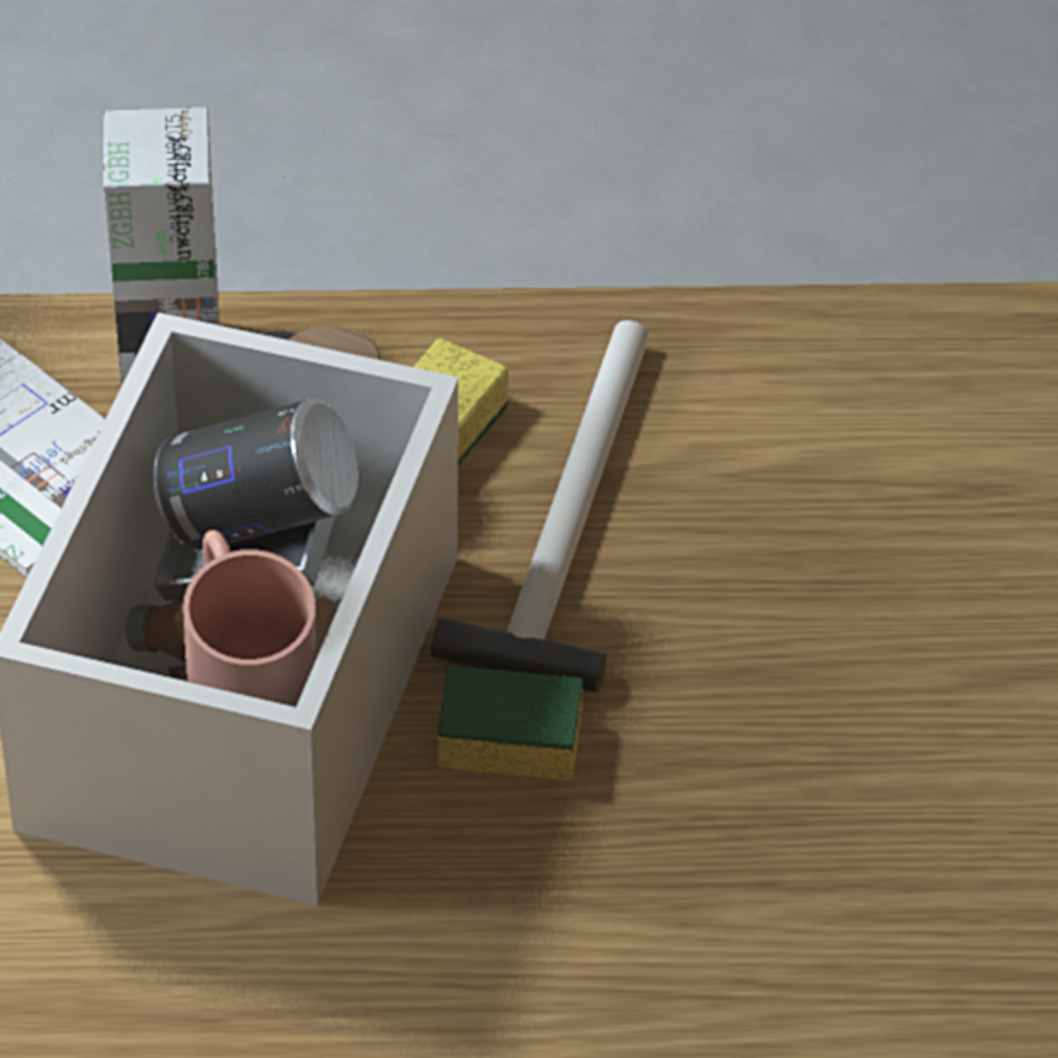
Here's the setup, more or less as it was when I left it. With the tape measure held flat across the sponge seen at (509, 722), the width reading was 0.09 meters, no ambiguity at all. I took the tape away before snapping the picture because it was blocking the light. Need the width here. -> 0.09 meters
